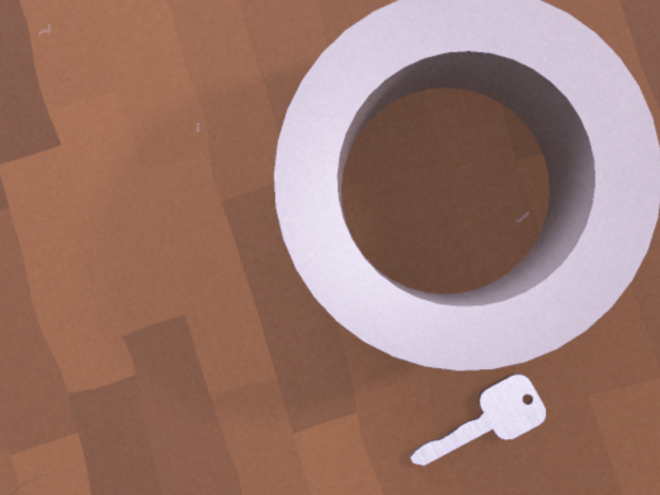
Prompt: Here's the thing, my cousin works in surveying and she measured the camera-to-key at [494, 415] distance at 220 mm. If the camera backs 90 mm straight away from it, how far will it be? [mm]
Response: 310 mm

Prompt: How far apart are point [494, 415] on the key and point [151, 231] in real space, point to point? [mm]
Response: 129 mm

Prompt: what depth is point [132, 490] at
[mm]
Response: 229 mm

